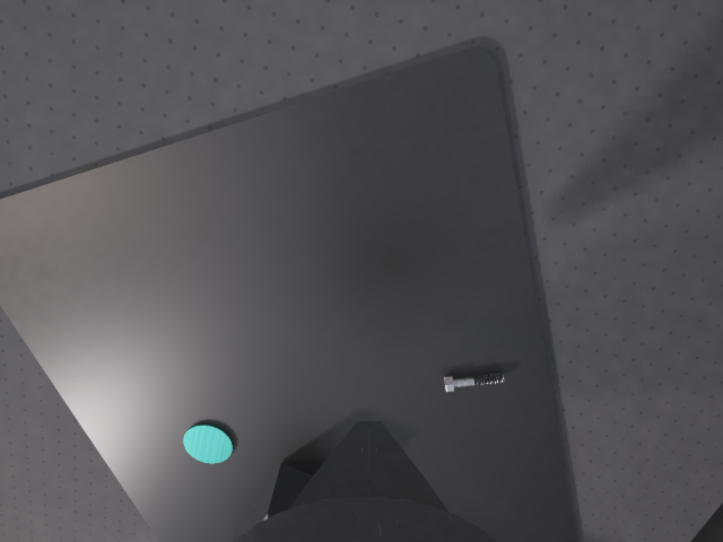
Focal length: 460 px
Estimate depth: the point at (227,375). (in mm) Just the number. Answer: 212
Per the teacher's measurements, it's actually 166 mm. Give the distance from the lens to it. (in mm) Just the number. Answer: 166
